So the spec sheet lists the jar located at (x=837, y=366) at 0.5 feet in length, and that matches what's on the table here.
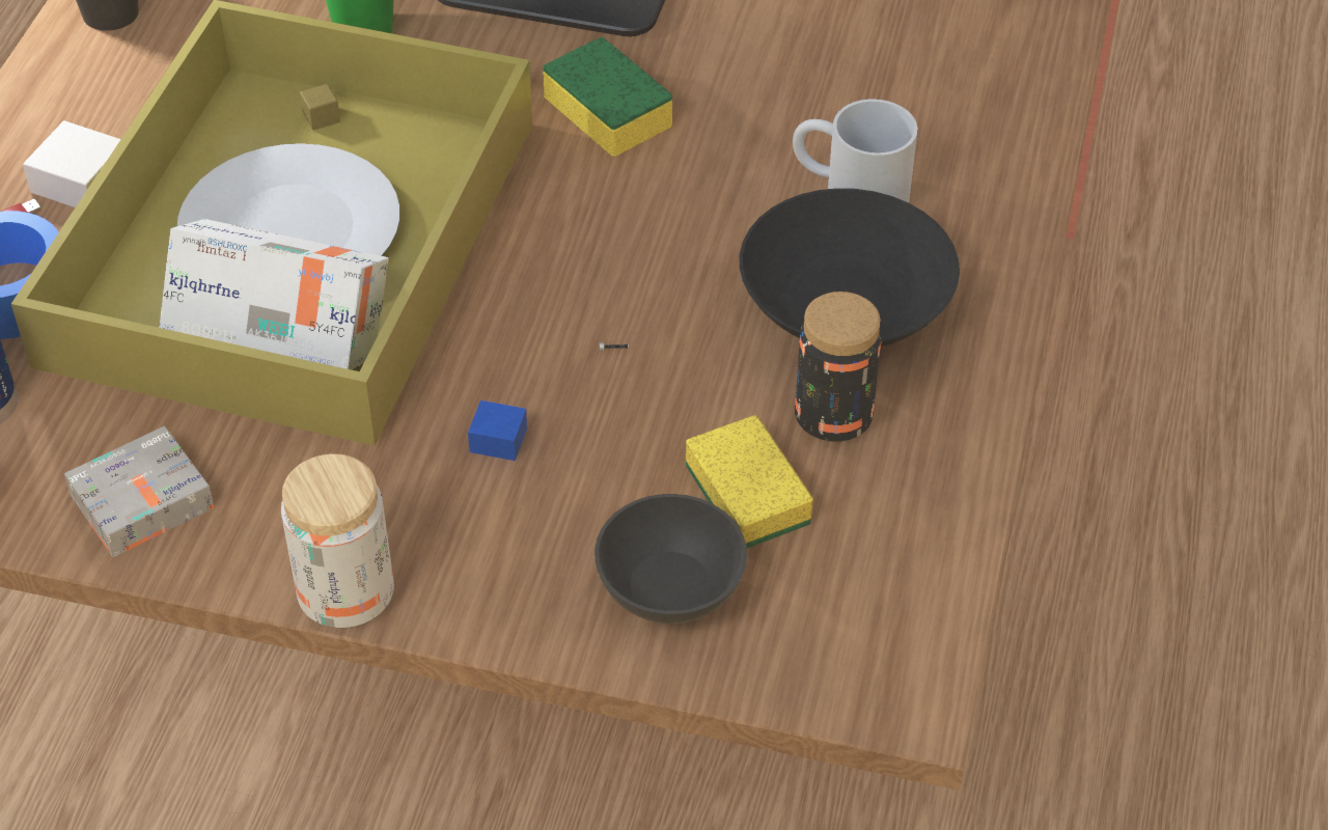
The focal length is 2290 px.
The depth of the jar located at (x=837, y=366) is 7.1 feet.
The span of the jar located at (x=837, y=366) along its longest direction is 0.5 feet.
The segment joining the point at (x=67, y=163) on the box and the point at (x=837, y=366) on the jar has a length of 2.9 feet.
